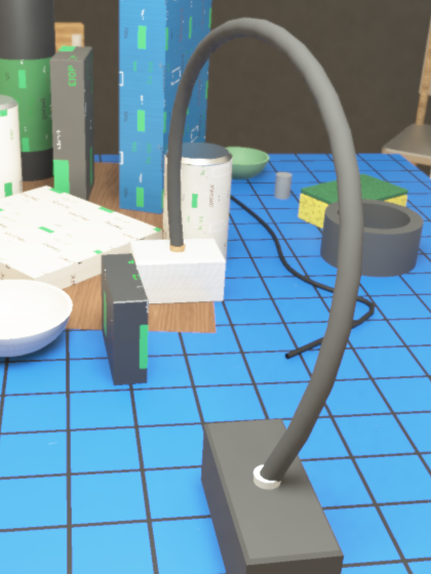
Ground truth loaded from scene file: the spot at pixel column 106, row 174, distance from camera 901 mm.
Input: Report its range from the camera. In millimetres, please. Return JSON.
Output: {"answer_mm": 901}
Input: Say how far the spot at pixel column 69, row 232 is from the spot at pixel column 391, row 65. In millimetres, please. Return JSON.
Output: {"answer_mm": 2119}
